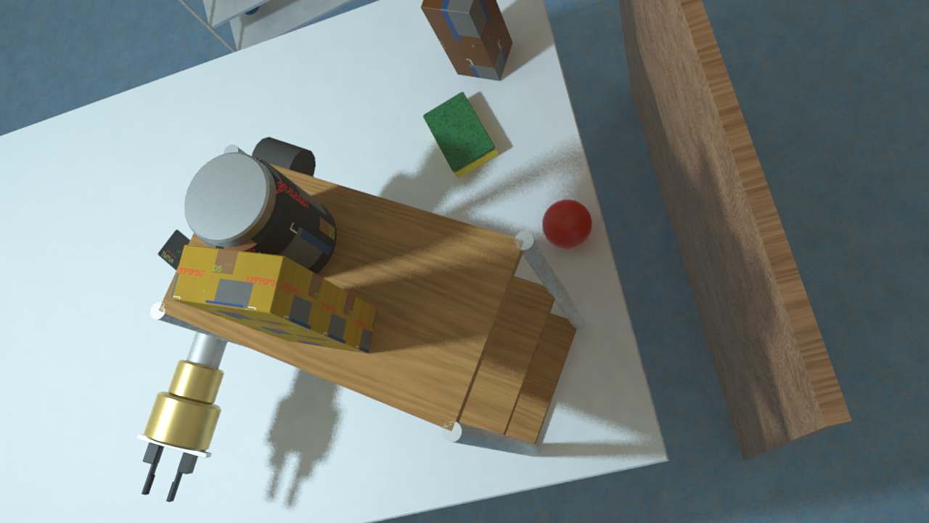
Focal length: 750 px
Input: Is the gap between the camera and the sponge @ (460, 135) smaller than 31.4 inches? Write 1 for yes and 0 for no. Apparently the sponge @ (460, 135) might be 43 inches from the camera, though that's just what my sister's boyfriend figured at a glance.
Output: 0.
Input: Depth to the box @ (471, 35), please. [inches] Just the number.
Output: 42.5
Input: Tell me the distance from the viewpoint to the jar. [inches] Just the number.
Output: 24.5
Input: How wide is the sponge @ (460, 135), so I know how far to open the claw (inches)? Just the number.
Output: 2.9
